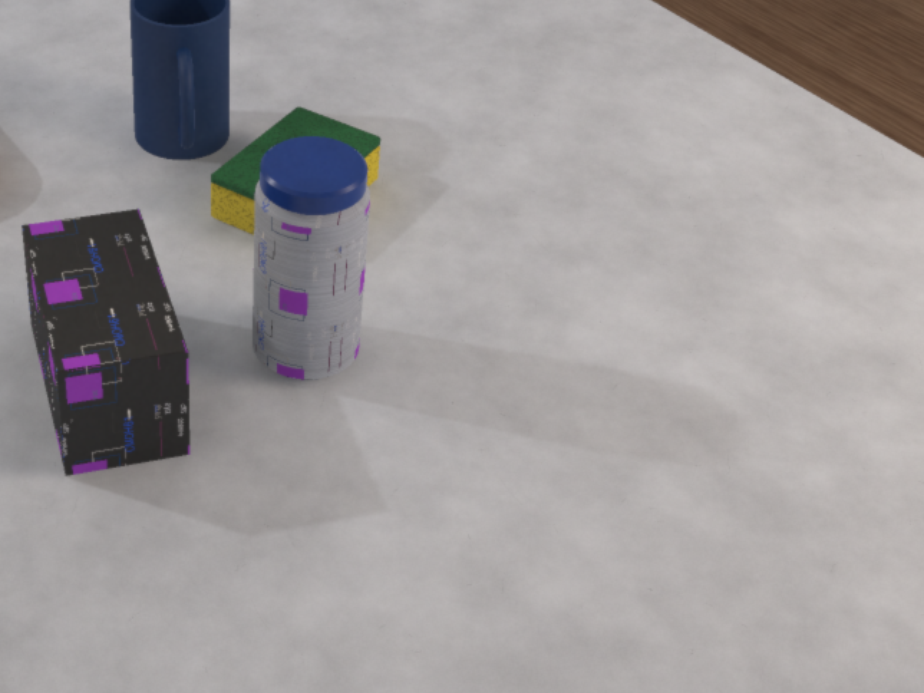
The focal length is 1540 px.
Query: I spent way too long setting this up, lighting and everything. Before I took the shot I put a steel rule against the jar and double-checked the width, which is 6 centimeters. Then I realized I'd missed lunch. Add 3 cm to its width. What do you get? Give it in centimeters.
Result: 9 cm
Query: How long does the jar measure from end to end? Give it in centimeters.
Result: 13.9 cm
